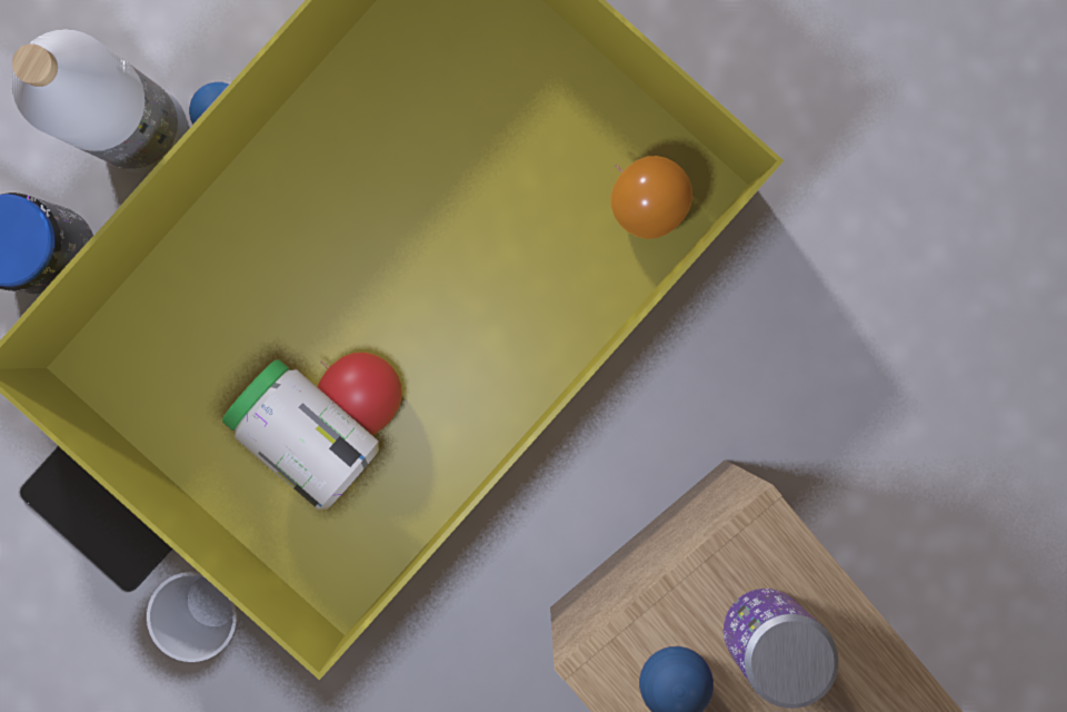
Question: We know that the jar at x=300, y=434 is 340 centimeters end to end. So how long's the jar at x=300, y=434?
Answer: I think there's been a mix-up: it looks like 12 centimeters, not 340 centimeters.

